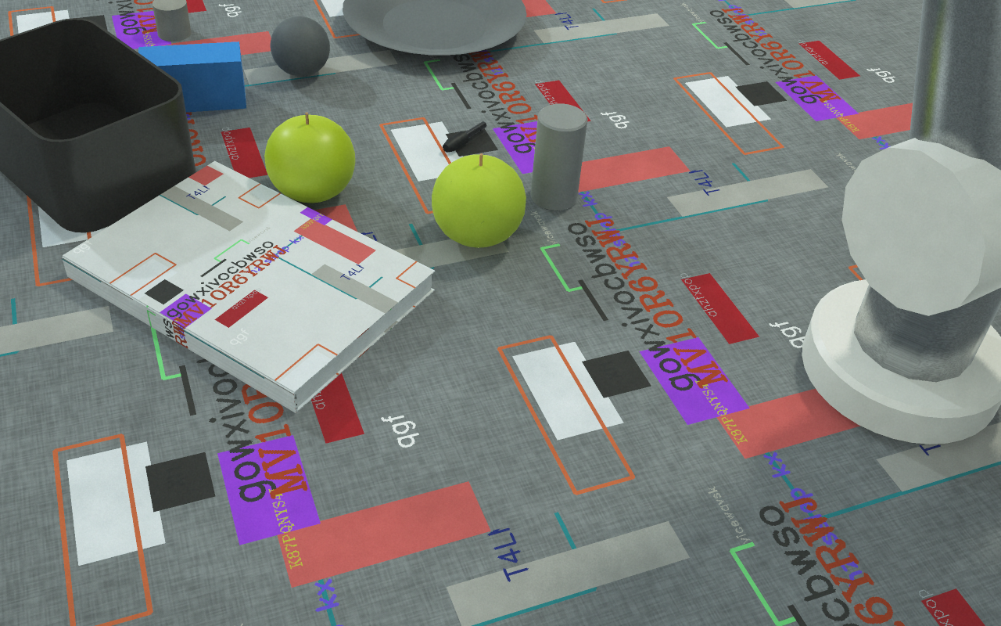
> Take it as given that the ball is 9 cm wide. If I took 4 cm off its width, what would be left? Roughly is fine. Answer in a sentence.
That comes to 5 cm.
